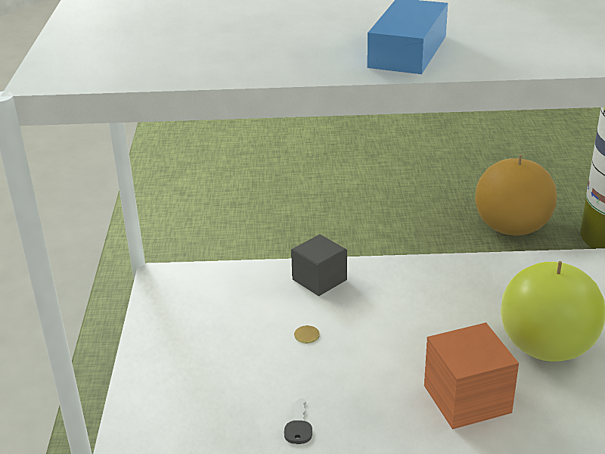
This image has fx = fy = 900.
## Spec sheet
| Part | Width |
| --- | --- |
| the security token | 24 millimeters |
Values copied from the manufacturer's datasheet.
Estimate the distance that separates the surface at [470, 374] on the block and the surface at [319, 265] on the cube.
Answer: approximately 182 millimeters
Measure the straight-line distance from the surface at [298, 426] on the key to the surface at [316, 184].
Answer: approximately 370 millimeters
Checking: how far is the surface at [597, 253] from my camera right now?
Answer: approximately 800 millimeters
